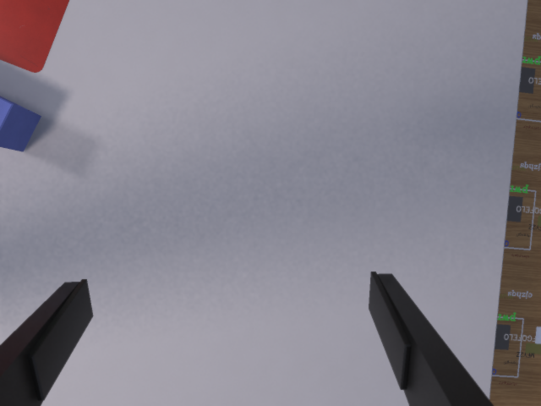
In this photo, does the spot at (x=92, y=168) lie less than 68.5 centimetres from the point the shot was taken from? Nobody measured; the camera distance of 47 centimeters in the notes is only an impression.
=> Yes.
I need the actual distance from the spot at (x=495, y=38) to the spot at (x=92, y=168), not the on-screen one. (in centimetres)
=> 42.5
